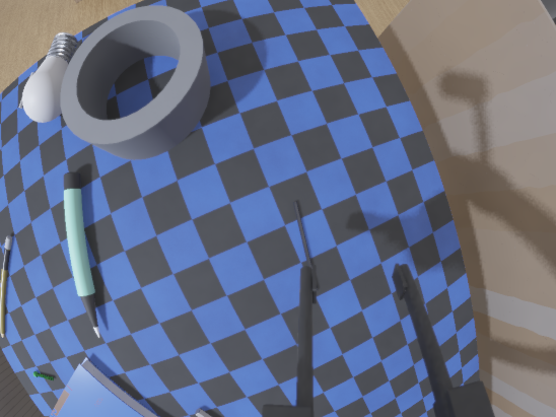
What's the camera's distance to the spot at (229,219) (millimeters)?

184 mm

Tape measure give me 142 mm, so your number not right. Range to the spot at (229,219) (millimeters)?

142 mm

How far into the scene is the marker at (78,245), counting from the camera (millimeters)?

121 mm

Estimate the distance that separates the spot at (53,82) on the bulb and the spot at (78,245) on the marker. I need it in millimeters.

97 mm

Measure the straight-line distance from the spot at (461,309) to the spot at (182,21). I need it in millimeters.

270 mm

